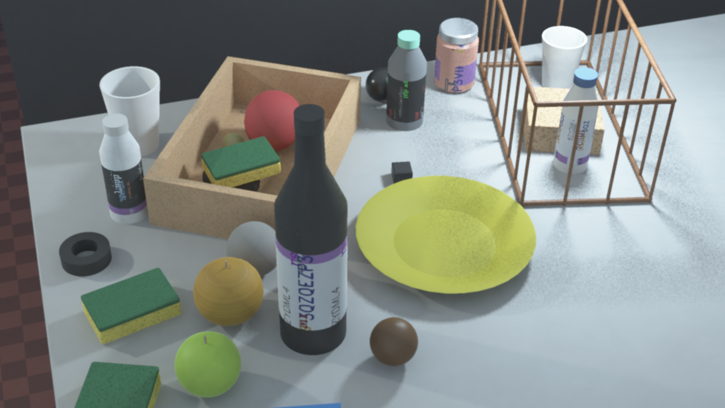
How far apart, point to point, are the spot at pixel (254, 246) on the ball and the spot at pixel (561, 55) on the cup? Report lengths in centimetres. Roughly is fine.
about 59 centimetres

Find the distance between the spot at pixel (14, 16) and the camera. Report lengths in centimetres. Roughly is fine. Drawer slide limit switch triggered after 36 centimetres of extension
about 177 centimetres

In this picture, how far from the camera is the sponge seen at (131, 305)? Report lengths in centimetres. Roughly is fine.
about 119 centimetres

